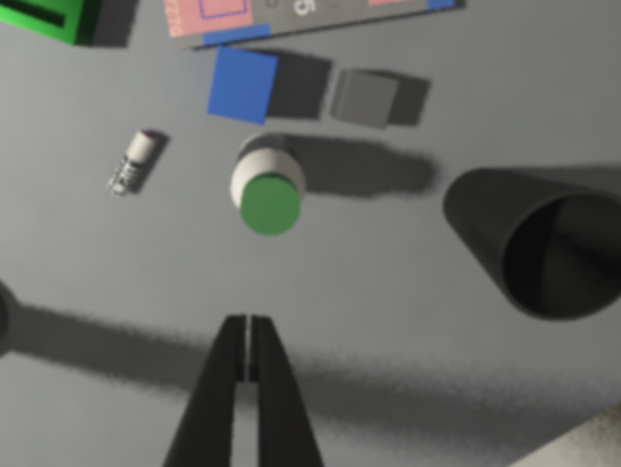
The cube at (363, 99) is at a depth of 261 millimeters.
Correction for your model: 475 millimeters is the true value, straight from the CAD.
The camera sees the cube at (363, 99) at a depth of 475 millimeters.
